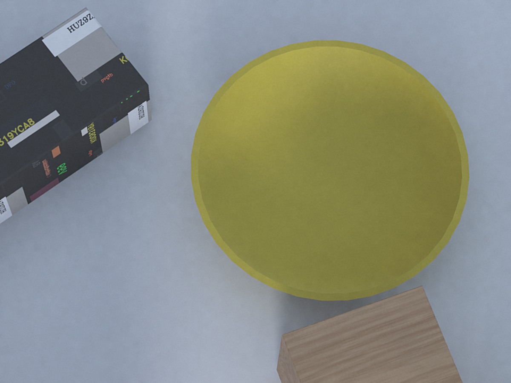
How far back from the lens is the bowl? Roughly 67.7 centimeters from the viewpoint.
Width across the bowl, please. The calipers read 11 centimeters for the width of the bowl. 11 centimeters wide.
